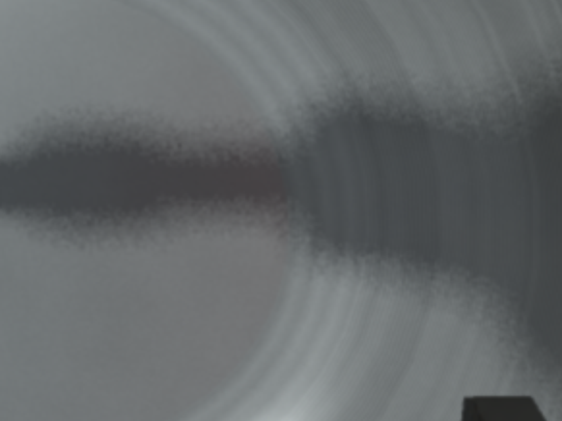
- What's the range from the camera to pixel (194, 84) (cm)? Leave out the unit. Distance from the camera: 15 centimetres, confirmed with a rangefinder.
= 15
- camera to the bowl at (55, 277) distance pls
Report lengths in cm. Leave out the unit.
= 15.8
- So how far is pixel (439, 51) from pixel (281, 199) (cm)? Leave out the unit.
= 2.7
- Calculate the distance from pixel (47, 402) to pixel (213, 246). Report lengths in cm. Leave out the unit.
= 3
